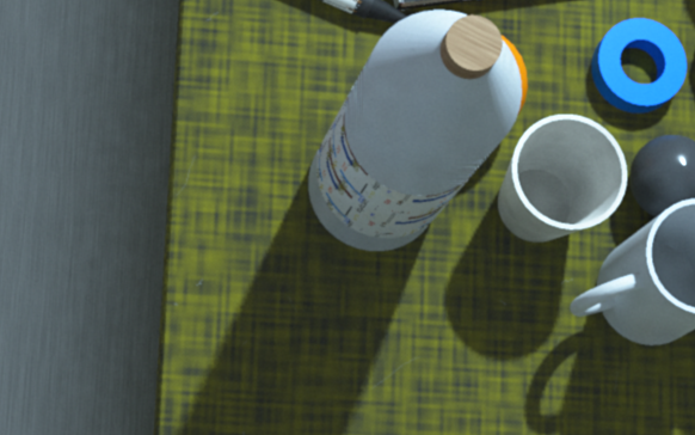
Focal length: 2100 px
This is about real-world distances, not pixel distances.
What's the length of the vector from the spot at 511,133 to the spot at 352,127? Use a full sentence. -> From the spot at 511,133 to the spot at 352,127 it is 23 centimeters.
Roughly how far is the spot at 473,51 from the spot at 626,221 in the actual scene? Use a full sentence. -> A string stretched from the spot at 473,51 to the spot at 626,221 would measure 35.6 centimeters.
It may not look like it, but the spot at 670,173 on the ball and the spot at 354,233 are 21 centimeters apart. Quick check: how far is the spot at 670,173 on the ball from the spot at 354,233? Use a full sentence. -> From the spot at 670,173 on the ball to the spot at 354,233 it is 21 centimeters.
